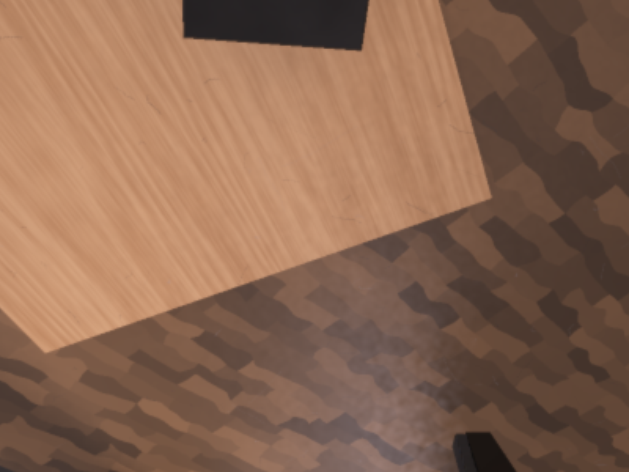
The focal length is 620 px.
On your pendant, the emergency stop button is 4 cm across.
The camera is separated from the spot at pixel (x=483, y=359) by 36 cm.
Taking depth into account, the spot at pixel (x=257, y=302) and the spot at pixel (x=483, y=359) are 14 cm apart.
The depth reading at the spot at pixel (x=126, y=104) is 26 cm.
